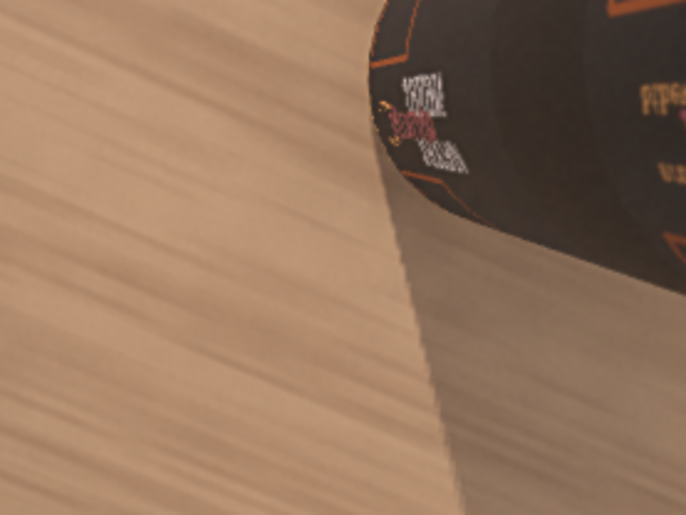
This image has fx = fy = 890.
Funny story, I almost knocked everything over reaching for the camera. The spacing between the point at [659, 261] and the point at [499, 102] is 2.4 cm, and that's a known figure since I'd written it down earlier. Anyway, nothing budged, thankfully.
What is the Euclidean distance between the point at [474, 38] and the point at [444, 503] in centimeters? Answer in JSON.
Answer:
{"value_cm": 9.9}
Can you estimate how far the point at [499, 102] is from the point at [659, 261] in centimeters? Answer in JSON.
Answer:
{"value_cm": 2.4}
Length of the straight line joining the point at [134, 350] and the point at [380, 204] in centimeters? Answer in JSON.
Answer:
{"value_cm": 5.1}
